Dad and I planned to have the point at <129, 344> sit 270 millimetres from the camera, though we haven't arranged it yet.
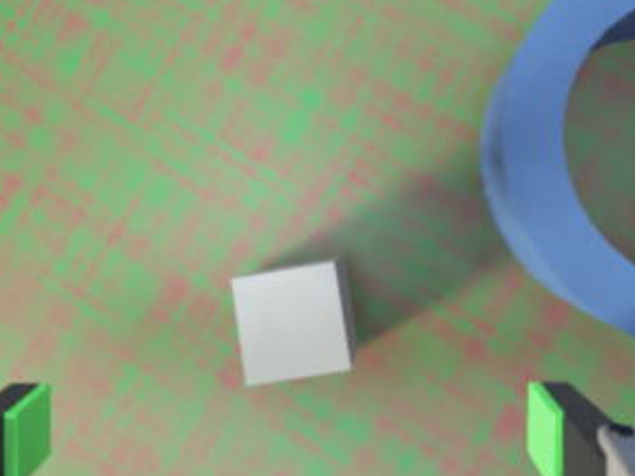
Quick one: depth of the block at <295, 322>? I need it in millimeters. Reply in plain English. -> Somewhere near 188 millimetres.
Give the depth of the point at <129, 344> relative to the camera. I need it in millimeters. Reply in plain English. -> Somewhere near 225 millimetres.
